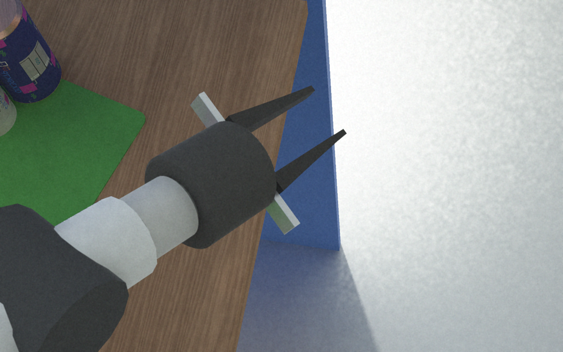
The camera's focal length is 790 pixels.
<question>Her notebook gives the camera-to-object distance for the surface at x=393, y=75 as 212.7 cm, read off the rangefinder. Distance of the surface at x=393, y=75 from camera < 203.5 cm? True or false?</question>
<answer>false</answer>
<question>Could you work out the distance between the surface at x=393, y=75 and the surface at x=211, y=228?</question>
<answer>about 162.7 cm</answer>
